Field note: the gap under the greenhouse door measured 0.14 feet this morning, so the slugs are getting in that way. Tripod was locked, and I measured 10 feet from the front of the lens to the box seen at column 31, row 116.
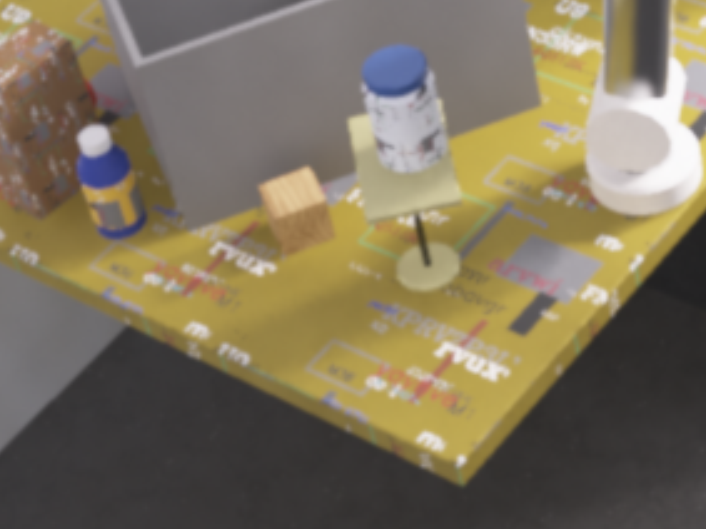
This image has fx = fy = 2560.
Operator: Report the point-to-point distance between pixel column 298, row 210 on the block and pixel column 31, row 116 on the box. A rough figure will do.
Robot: 1 foot
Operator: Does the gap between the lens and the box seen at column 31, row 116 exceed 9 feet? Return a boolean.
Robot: true
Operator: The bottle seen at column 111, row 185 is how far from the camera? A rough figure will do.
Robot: 10 feet
